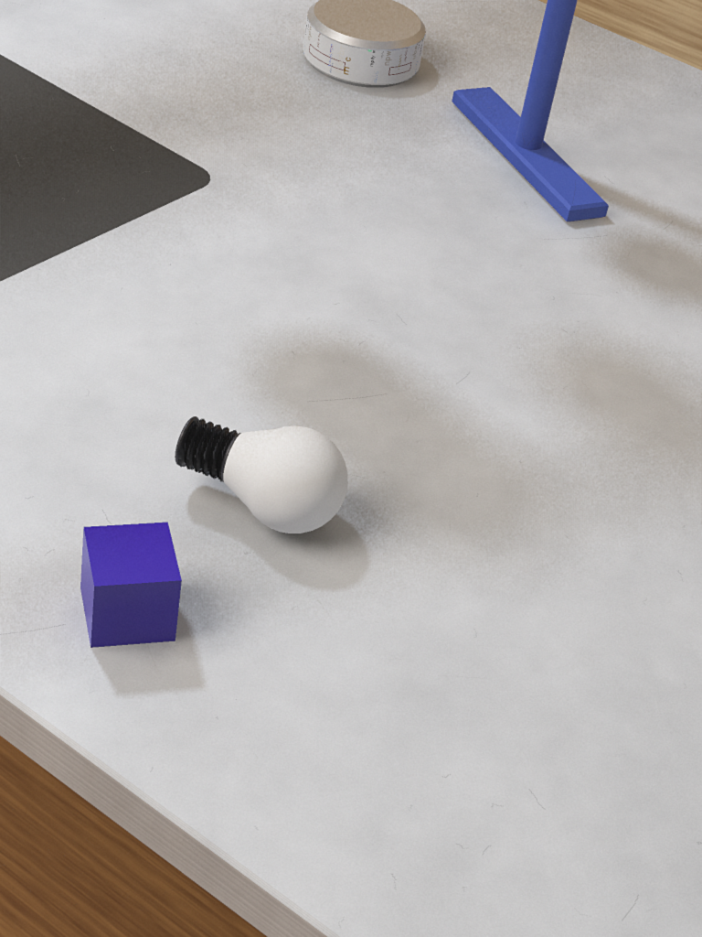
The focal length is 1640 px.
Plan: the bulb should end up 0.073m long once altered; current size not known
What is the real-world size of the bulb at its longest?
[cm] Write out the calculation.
Distance from the camera ≈ 77.3 cm
Endpoints: (192, 470), (347, 484)
Size in pixels = sqrt((347 - 192)^2 + (484 - 470)^2) = 156 px
Physical size = distance from the camera * size in pixels / focal length = 77.3 * 156 / 1640 = 7.4 cm
